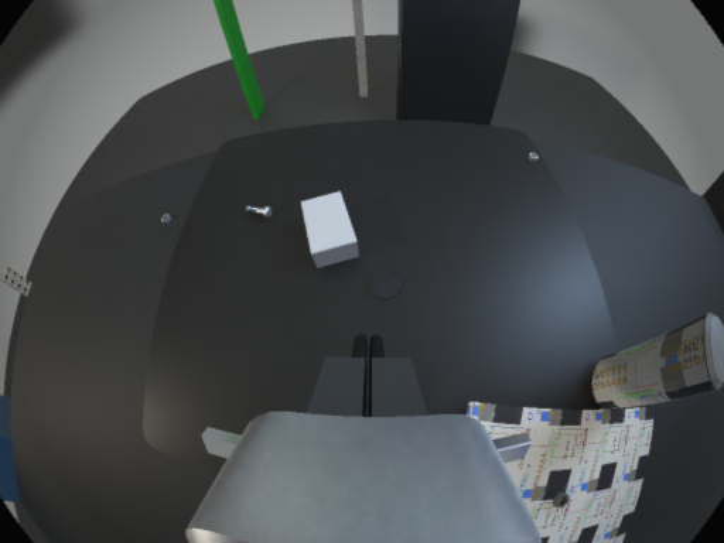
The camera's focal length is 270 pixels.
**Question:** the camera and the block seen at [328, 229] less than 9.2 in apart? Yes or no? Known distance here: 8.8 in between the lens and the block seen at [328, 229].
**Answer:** yes

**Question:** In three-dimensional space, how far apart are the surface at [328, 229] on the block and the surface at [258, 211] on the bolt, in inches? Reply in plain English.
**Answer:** 3.8 in

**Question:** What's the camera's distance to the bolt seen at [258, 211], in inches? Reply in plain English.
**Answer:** 10.4 in from the camera.

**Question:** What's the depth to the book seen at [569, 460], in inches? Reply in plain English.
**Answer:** The camera is 5.1 in from the book seen at [569, 460].

